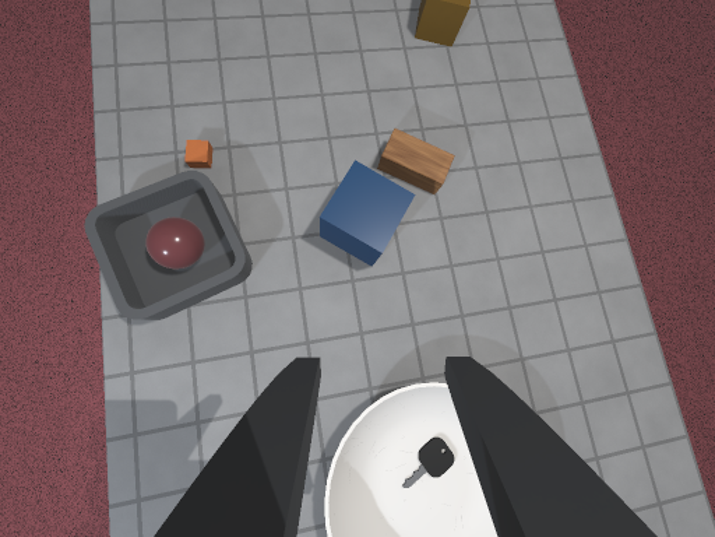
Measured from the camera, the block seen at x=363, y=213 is 10.3 in away.
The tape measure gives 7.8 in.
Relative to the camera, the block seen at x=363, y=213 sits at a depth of 7.8 in.
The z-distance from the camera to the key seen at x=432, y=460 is 8.4 in.
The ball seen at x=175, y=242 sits 7.6 in from the camera.
